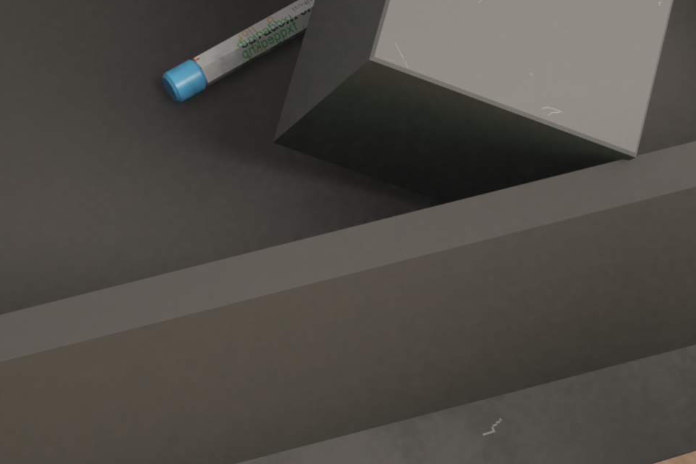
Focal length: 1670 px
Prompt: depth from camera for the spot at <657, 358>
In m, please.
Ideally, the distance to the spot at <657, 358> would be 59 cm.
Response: 0.455 metres

